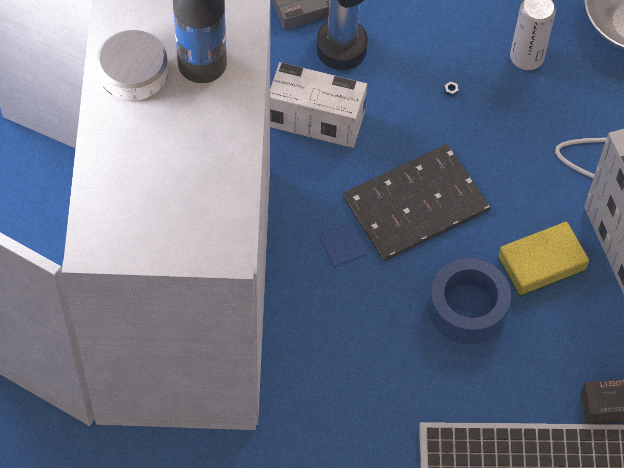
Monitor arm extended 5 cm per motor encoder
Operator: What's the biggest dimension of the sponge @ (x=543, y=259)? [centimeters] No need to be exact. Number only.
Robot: 11
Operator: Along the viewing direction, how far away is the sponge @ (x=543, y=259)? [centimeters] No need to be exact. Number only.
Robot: 250
